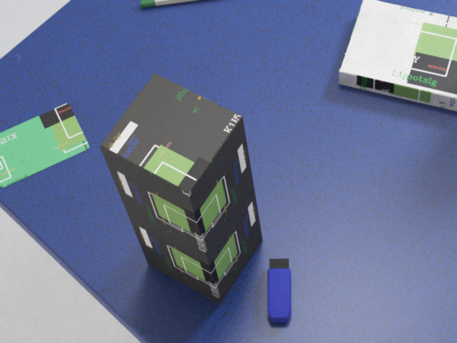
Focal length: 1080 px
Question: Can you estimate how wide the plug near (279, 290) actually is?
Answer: approx. 19 millimetres

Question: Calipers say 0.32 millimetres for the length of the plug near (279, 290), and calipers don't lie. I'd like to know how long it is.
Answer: 0.32 millimetres can't be right. It looks like about 52 millimetres.

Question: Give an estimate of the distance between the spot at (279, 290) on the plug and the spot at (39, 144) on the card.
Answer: approx. 263 millimetres

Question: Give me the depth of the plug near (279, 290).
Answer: approx. 873 millimetres

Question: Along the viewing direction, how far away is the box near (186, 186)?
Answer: approx. 708 millimetres

